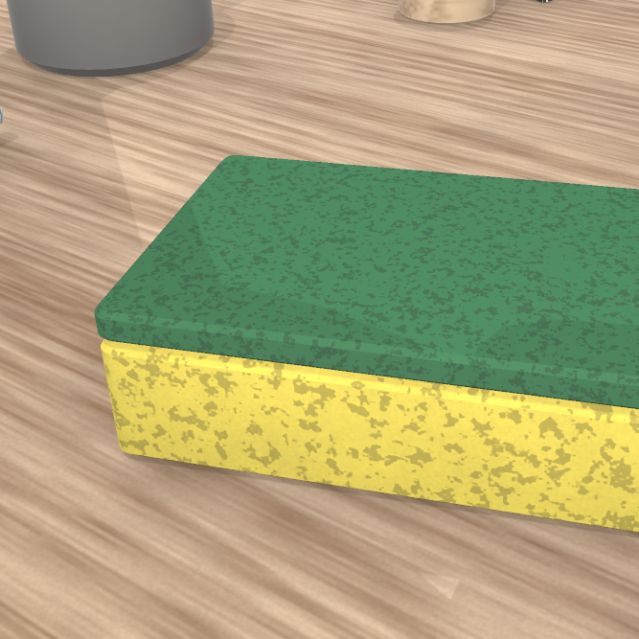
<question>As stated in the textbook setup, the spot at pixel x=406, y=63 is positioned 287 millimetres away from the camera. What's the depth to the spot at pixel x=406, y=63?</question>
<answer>That's 287 millimetres.</answer>
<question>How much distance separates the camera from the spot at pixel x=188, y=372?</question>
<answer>That's 141 millimetres.</answer>
